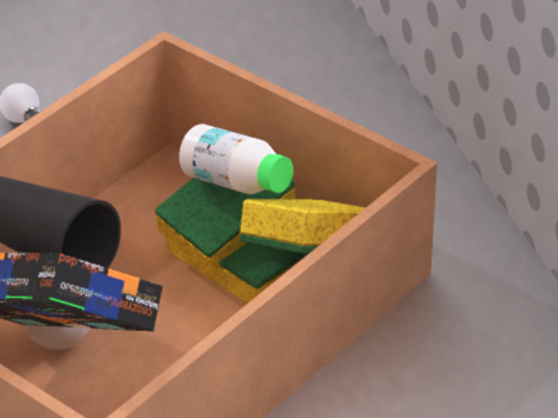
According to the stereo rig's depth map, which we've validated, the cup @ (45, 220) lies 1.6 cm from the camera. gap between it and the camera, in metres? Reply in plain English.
About 1.55 meters, going by the photo. Is 1.6 cm a typo?
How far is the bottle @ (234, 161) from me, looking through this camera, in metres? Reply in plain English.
The bottle @ (234, 161) sits about 1.62 meters away.
